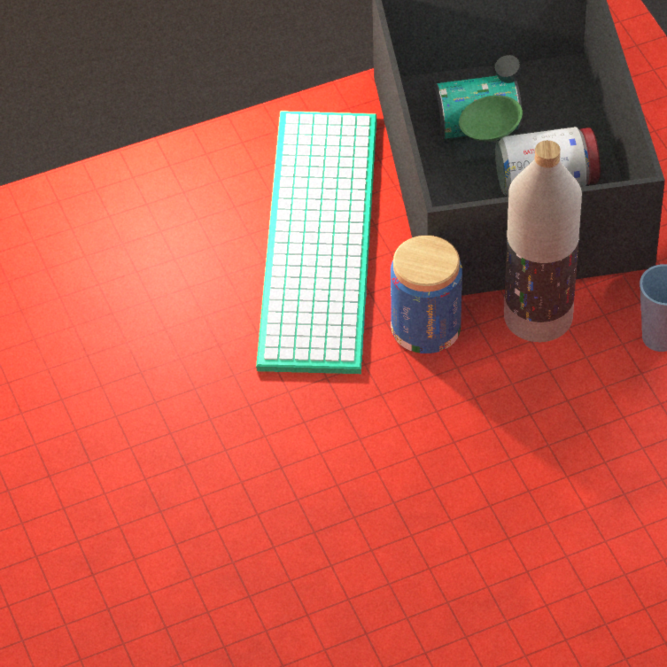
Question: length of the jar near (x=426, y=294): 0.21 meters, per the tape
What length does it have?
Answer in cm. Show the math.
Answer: Physical size = 21.0 cm (given)
Answer: 21.0 cm
